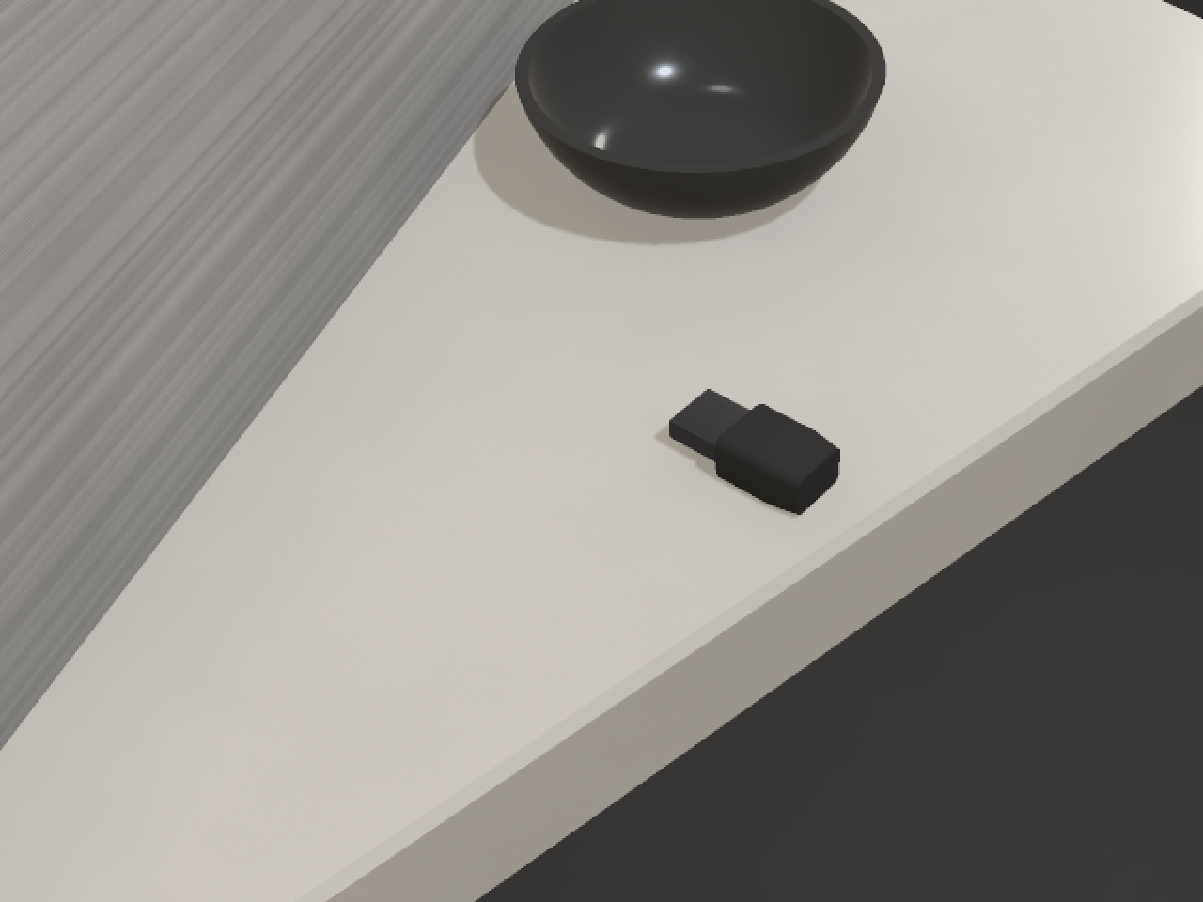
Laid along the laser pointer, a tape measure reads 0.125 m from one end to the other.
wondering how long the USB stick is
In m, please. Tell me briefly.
0.032 m end to end.
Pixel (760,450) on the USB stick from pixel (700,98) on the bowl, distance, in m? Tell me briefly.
Estimated: 0.127 m.
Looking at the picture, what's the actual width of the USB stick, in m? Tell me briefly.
Looks like 0.016 m.
